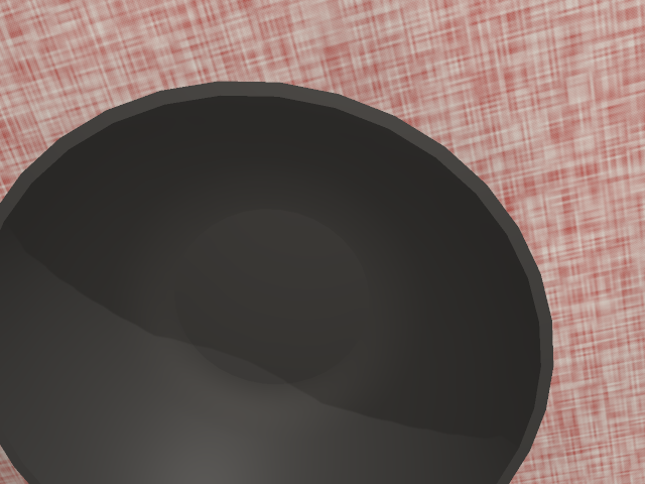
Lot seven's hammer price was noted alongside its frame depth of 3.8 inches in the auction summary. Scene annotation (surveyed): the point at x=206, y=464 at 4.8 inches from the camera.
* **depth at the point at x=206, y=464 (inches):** 4.8
